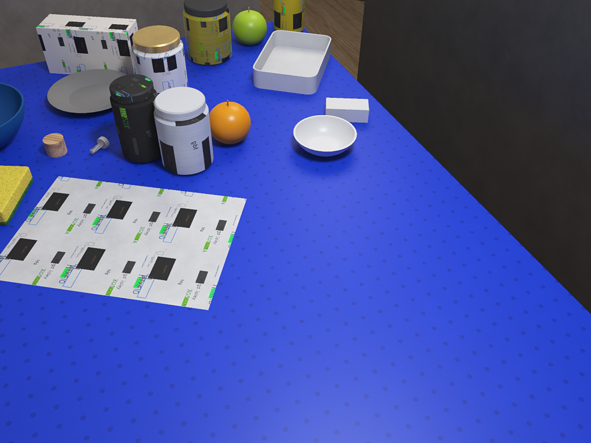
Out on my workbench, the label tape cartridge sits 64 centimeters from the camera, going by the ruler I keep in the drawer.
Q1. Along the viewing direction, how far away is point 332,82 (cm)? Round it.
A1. Point 332,82 sits about 110 centimeters away.

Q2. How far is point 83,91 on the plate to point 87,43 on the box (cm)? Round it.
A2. Straight line: 9 centimeters.

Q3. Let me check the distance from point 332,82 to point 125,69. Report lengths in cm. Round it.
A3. They're about 39 centimeters apart.

